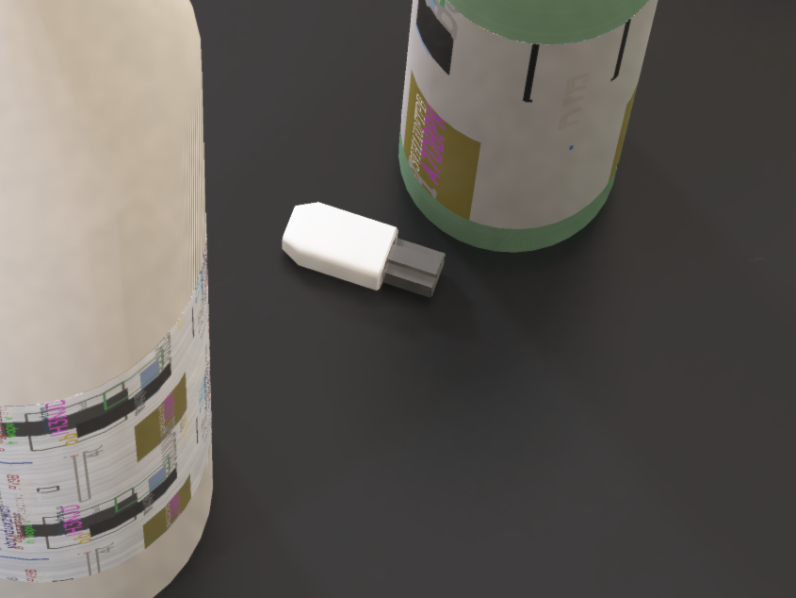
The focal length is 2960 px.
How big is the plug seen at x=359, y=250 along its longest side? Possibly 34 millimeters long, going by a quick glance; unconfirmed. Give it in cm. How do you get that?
Depth ~ 84.2 cm
Edges: (286, 226), (438, 275)
Apparent span = sqrt((438 - 286)**2 + (275 - 226)**2) = 160 px
True span = depth * apparent span / focal length = 84.2 * 160 / 2960 = 4.6 cm
